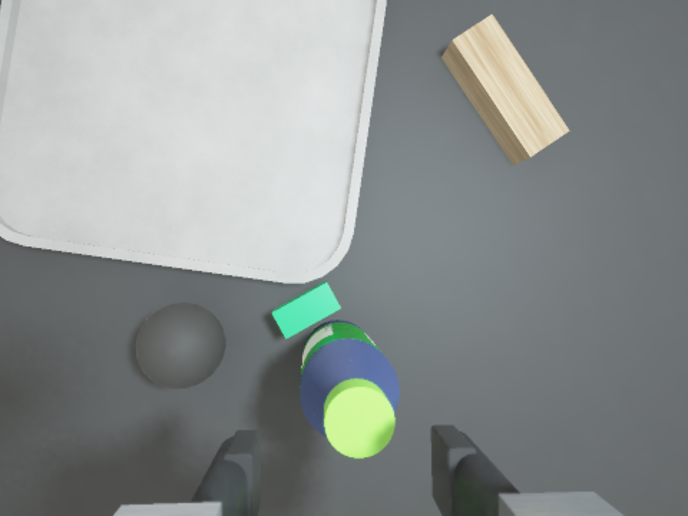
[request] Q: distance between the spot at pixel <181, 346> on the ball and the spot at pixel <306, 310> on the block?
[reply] 82 mm
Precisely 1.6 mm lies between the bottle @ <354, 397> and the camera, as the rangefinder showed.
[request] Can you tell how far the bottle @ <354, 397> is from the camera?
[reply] I think there's been a mix-up: it looks like 177 mm, not 1.6 mm.
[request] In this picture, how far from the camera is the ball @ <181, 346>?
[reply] The ball @ <181, 346> sits about 248 mm away.
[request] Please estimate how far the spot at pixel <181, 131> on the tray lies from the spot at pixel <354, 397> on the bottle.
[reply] Roughly 234 mm.
